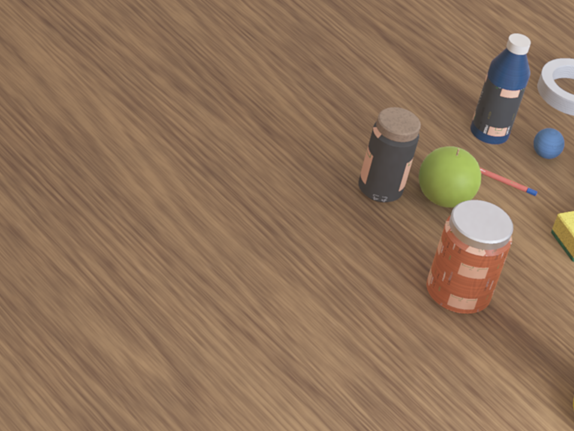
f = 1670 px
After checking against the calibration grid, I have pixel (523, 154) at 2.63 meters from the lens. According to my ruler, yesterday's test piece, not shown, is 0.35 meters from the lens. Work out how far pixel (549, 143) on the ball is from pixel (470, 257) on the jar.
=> About 0.41 meters
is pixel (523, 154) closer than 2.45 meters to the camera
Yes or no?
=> No
